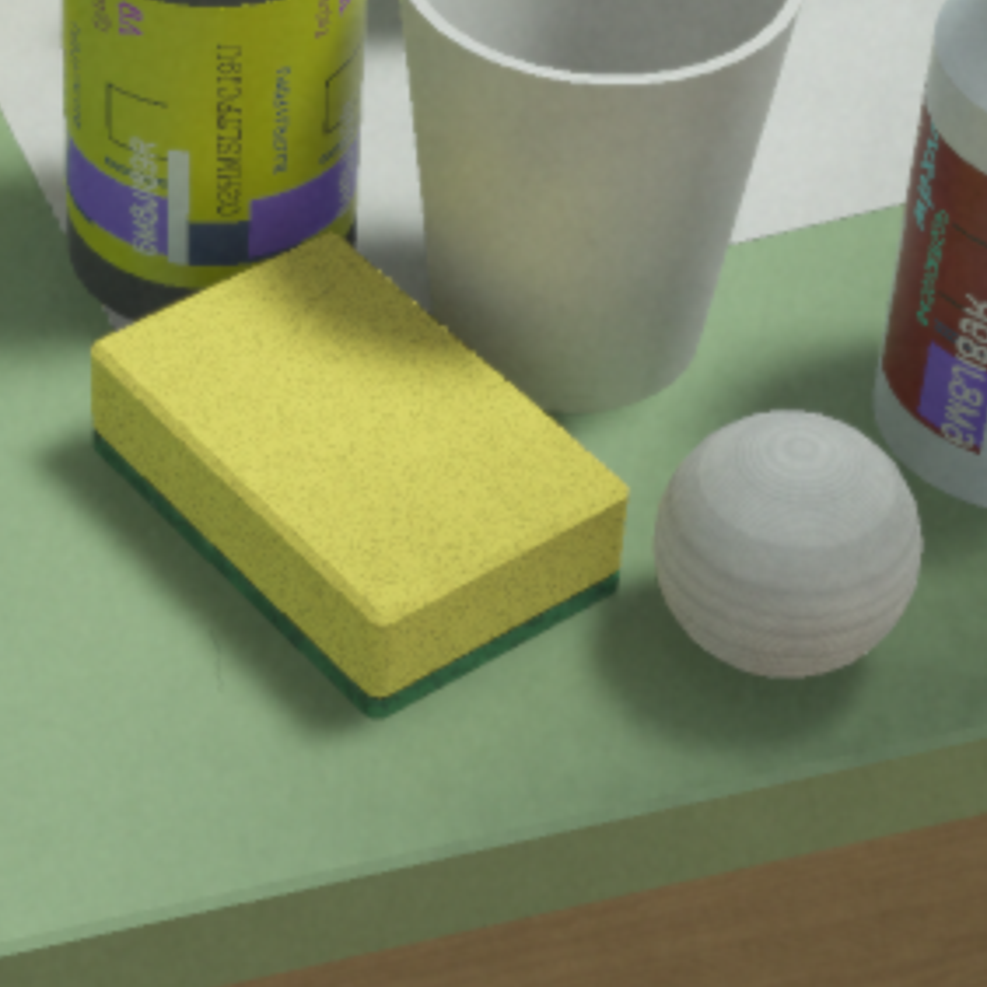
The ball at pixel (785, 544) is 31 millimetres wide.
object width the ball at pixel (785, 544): 31 millimetres
